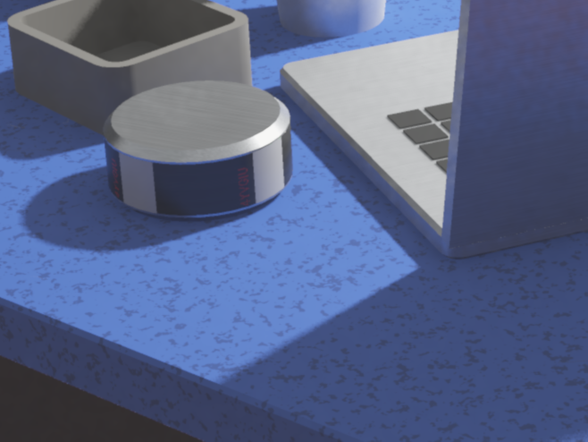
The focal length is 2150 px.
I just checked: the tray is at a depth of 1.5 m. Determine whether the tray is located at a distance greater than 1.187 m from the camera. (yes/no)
yes
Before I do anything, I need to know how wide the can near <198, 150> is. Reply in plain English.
0.109 m wide.
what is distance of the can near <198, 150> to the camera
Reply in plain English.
1.236 m from the camera.
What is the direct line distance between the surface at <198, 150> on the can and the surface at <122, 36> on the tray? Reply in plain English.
0.282 m
